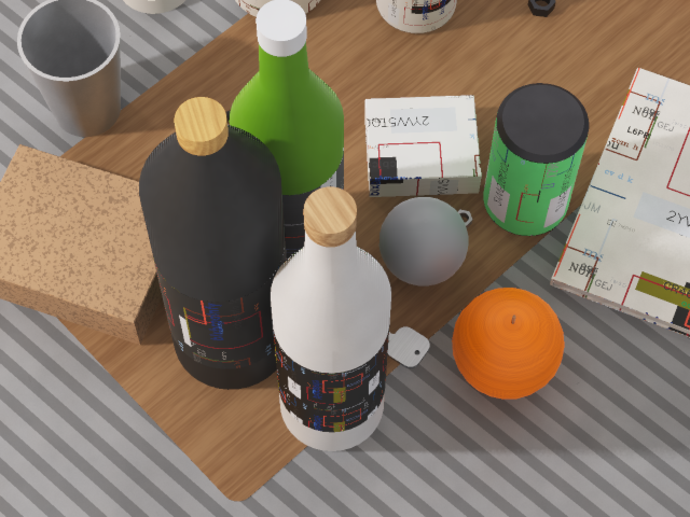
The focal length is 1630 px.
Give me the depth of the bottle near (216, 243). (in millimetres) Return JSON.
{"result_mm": 981}

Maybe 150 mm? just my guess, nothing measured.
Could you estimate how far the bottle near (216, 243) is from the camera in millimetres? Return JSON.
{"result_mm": 981}

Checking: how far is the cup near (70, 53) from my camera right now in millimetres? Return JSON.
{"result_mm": 1273}

